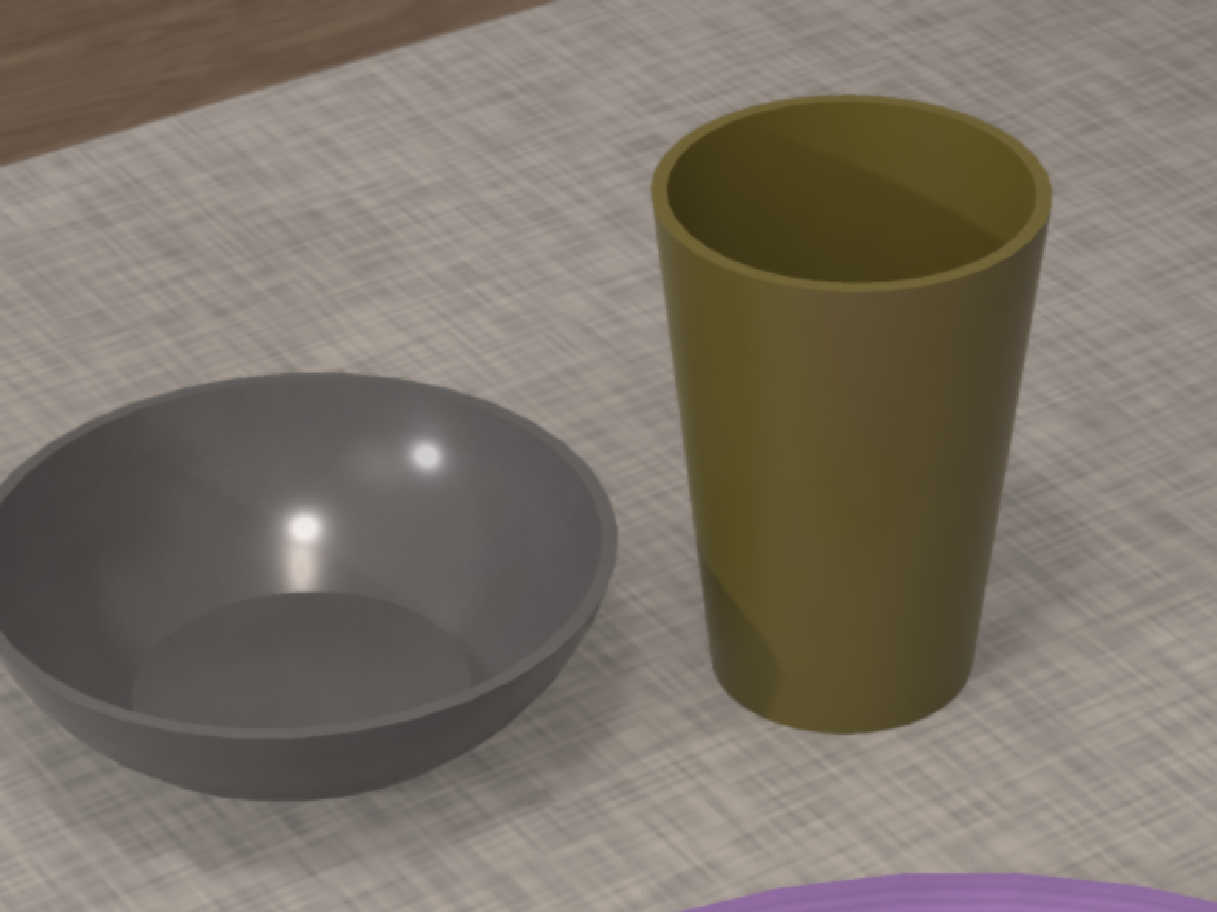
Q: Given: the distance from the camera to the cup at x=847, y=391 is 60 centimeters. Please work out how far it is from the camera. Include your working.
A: Depth = 60.0 cm (your figure)
So the depth is 60.0 cm.
